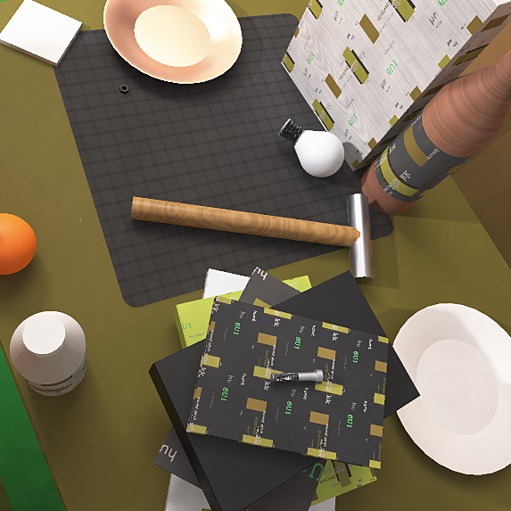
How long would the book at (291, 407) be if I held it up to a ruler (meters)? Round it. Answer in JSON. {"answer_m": 0.17}
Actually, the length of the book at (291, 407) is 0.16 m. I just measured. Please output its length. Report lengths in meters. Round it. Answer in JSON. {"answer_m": 0.16}
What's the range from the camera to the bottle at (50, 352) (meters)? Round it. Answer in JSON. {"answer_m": 0.38}
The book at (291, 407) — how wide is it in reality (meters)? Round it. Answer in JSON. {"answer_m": 0.11}
